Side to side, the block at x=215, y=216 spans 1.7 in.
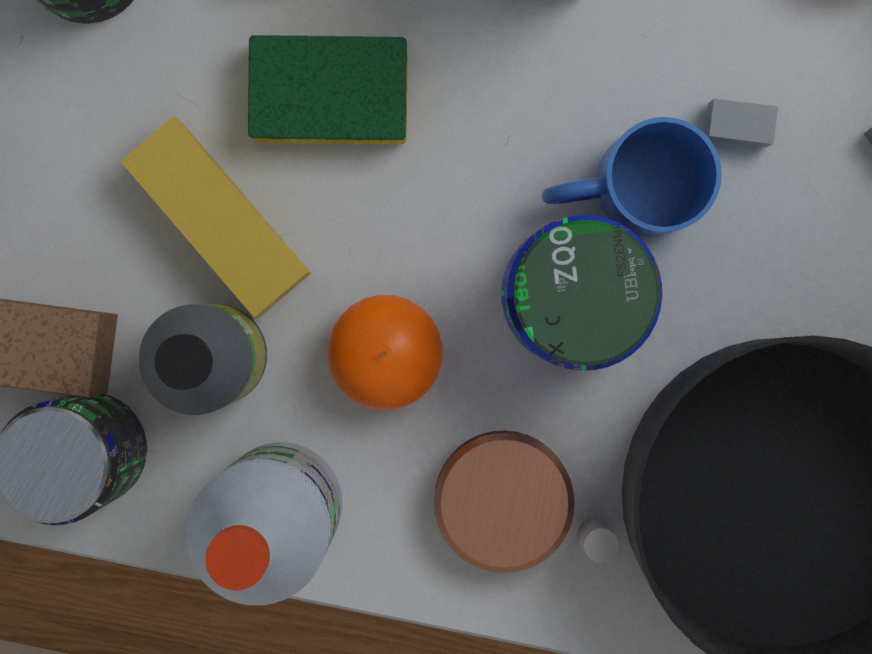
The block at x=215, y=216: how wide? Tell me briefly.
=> 1.7 in
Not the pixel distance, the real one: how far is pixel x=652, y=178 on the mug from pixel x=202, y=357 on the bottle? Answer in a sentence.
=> I get 13.1 in.
